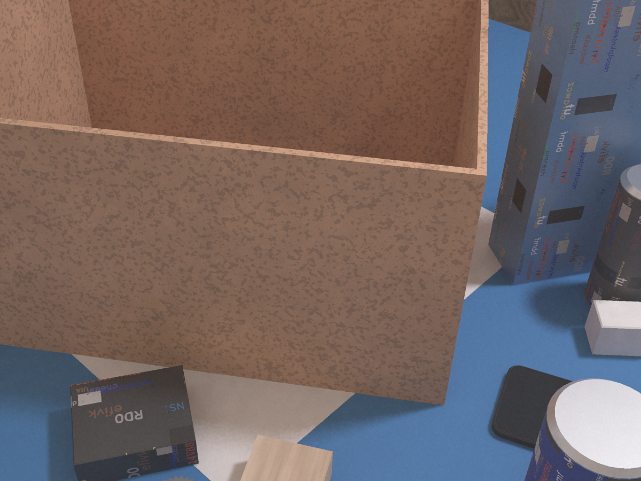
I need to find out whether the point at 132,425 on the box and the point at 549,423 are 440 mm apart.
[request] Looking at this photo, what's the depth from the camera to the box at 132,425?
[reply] It's about 591 mm away.
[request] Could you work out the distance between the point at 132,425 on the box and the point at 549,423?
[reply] About 287 mm.
